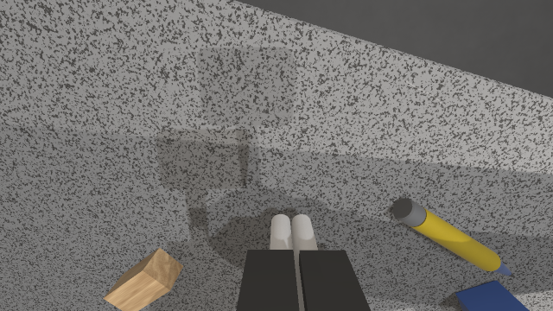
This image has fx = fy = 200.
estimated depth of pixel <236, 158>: 0.15 m
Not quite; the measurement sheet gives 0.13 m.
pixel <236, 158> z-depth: 0.13 m
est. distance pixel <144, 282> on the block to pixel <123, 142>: 0.1 m
